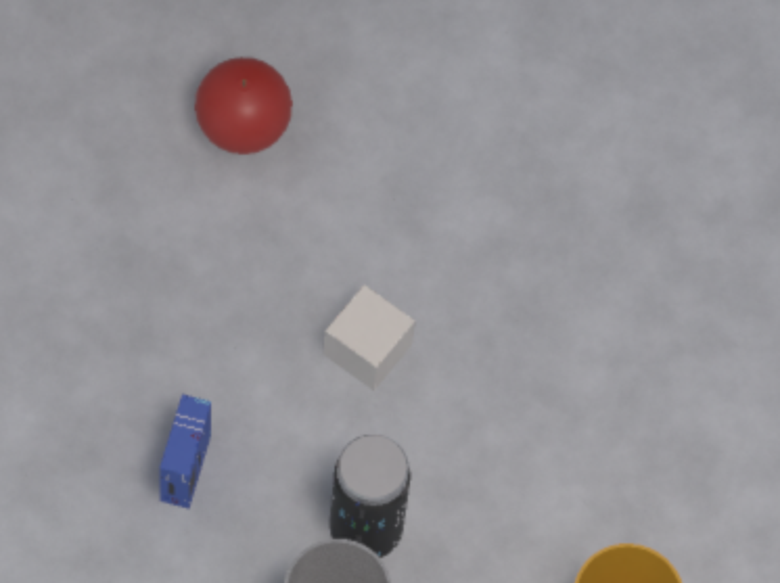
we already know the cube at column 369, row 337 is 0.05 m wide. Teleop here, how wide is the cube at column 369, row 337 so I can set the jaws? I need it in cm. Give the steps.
Physical size = 5.0 cm (as stated)
Answer: 5.0 cm
